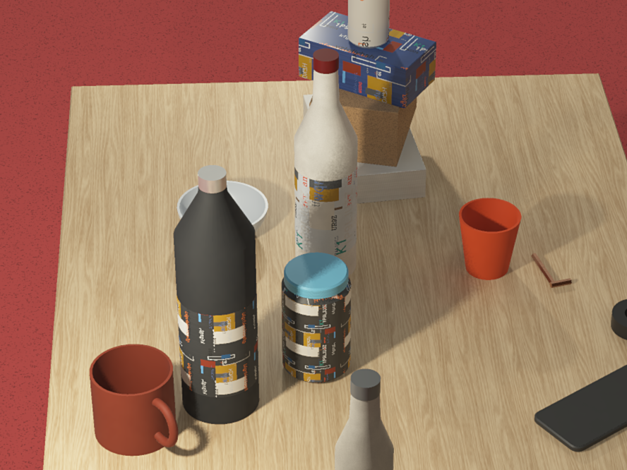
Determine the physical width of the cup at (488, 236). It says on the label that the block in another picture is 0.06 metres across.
0.07 metres
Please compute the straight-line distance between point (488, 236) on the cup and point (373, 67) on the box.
0.29 metres
